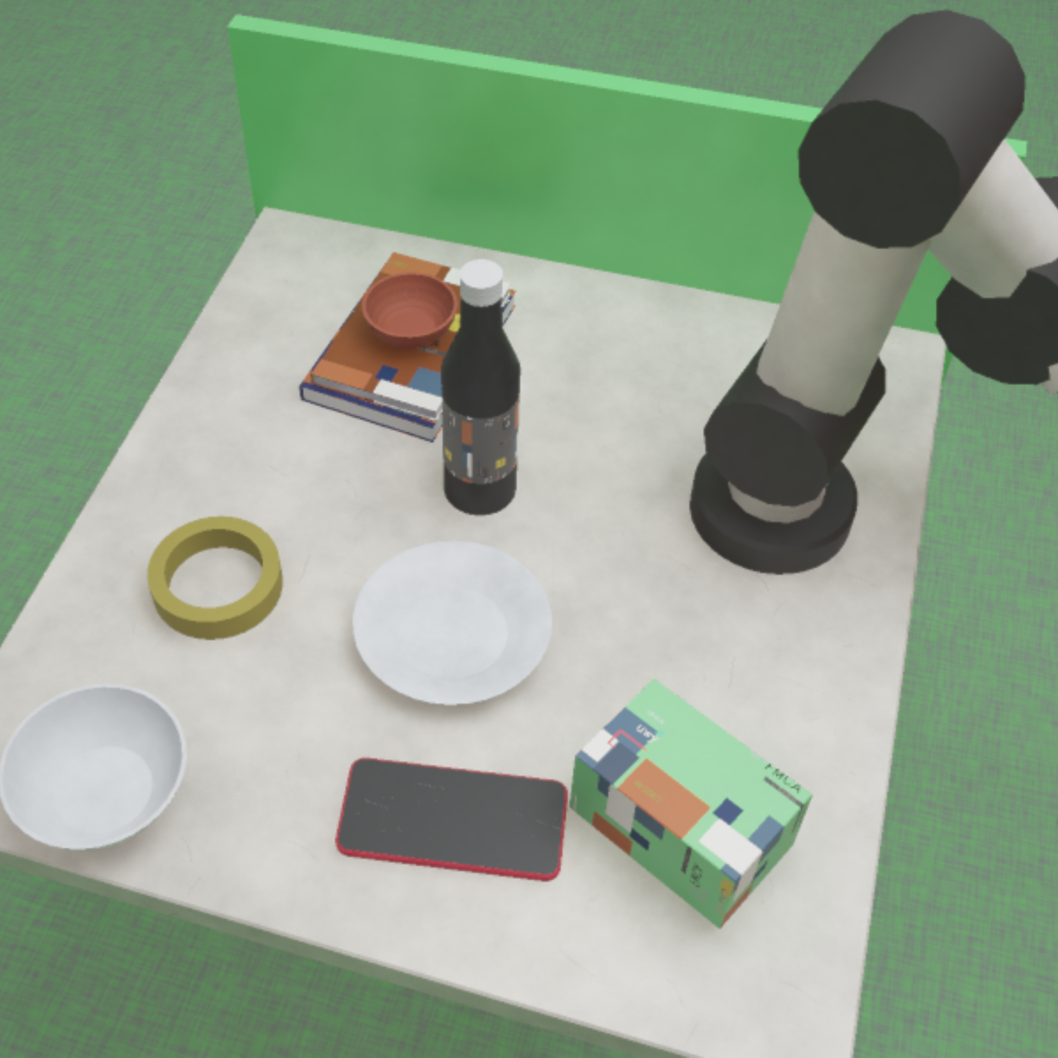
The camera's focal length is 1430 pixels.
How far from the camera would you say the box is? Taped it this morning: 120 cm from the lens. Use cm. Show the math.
Distance ≈ 120.0 cm (given)
No estimate is needed, so the answer is 120.0 cm.
